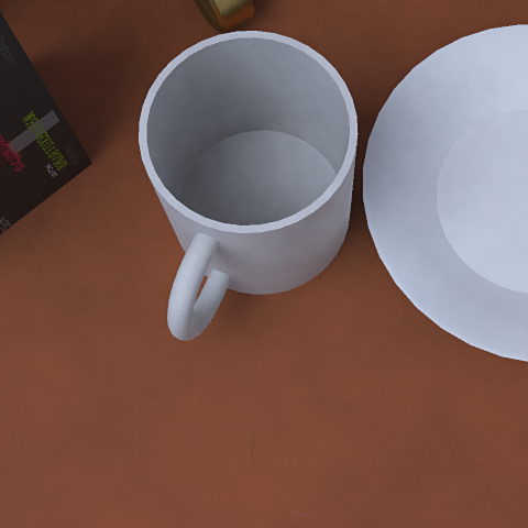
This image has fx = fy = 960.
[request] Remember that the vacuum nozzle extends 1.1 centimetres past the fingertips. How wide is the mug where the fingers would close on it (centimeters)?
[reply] Approximately 7.5 centimetres
